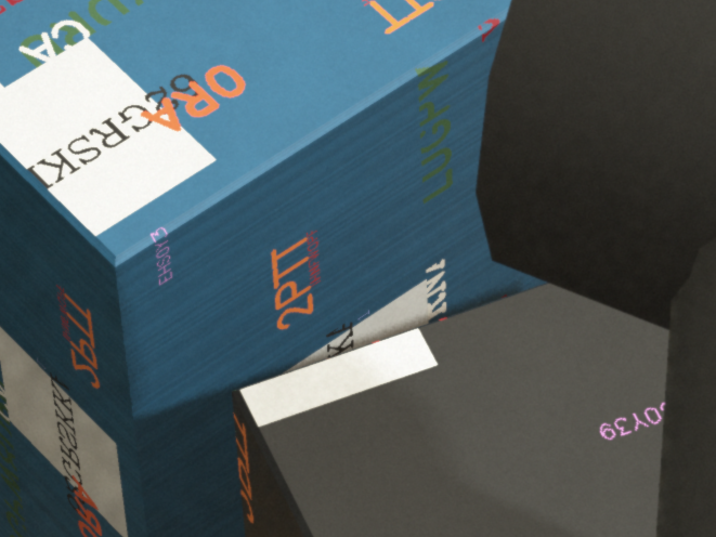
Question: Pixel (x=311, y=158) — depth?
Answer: It's about 0.618 metres away.

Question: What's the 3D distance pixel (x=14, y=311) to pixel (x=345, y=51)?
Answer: Roughly 0.058 metres.

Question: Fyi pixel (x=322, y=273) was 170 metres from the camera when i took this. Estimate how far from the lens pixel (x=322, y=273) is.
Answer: It looks closer to 0.636 metres, so I'd double-check that 170 metres.

